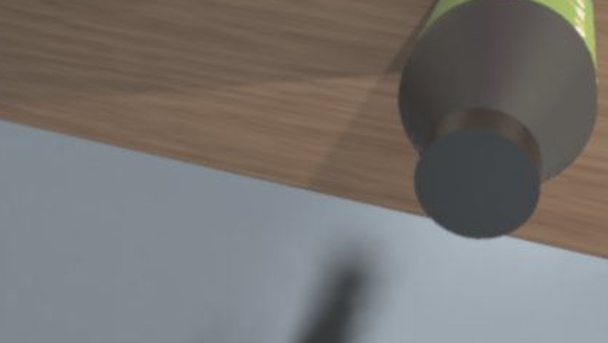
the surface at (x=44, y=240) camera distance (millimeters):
1593
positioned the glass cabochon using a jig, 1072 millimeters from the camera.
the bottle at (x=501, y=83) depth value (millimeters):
214
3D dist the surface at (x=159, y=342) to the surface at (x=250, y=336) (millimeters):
199
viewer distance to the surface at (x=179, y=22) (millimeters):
394
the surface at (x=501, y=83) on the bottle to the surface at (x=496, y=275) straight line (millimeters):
1168
